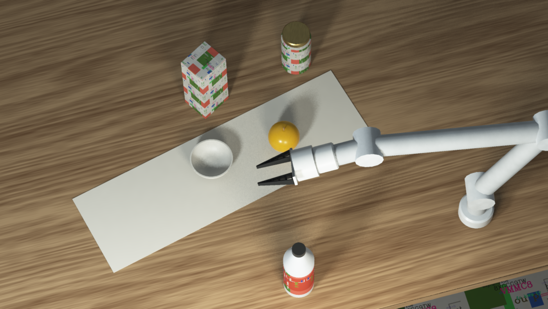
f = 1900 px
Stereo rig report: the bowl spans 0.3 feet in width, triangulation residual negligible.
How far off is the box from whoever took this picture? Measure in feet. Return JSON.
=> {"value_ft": 13.1}
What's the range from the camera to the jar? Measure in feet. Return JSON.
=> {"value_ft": 13.4}
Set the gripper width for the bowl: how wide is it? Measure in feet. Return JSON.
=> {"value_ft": 0.3}
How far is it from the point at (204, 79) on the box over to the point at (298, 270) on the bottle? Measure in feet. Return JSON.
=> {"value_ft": 1.5}
